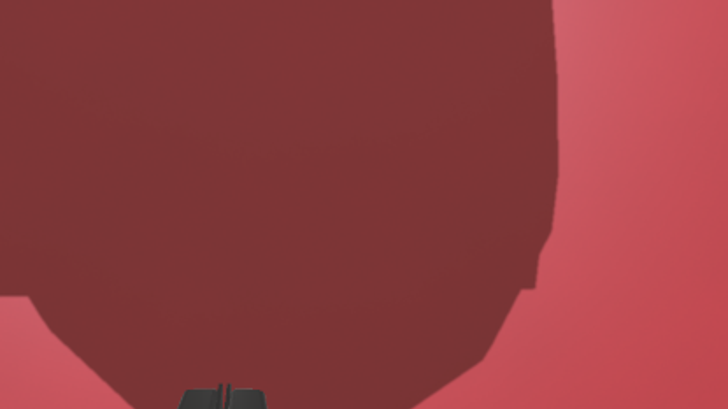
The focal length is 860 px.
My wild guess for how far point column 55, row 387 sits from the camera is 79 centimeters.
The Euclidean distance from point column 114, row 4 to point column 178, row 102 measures 2 centimeters.
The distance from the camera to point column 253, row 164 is 17 centimeters.
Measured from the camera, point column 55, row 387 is 19 centimeters away.
